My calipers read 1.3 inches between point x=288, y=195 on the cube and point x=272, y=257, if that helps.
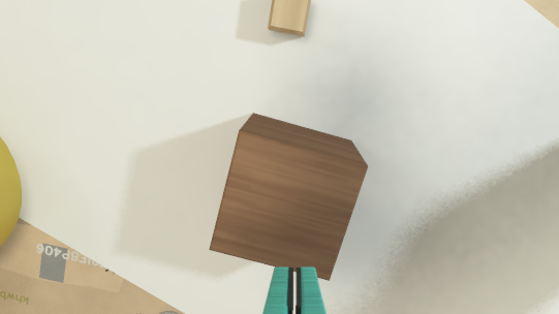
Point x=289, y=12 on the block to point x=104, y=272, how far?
8.1 inches
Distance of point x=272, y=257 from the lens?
7.6 inches
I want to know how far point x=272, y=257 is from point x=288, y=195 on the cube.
1.3 inches
